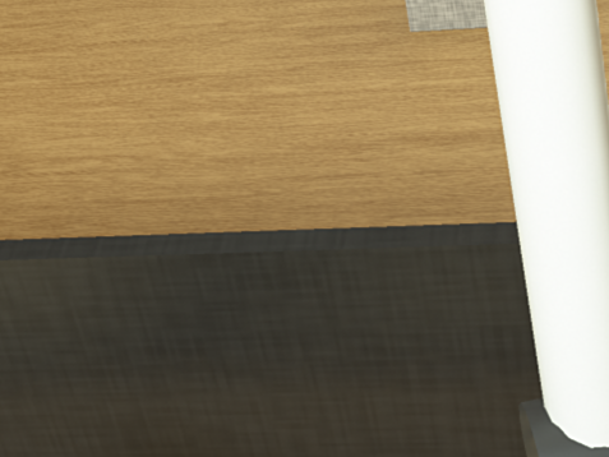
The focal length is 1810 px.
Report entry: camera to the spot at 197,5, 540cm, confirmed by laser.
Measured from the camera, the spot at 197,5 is 540cm away.
